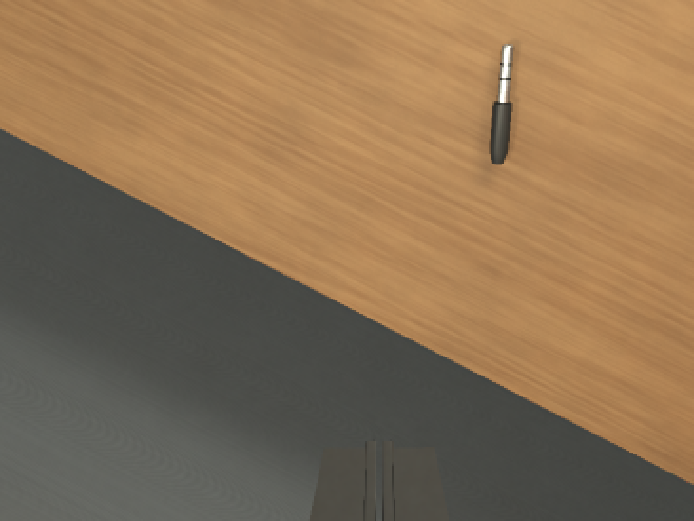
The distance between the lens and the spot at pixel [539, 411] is 94.5cm.
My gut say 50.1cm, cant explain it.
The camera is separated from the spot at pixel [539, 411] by 94.5cm.
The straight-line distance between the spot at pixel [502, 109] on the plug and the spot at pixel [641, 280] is 13.2cm.
